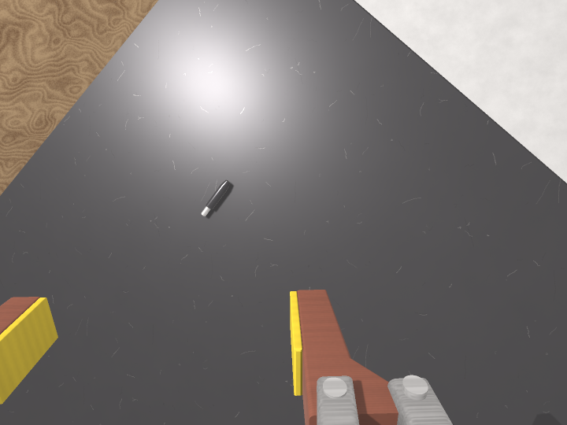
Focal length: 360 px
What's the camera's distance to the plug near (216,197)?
14.3 inches
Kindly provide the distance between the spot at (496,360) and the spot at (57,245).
18.5 inches
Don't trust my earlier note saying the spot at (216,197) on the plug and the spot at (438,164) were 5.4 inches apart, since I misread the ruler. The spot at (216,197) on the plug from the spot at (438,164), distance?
8.4 inches
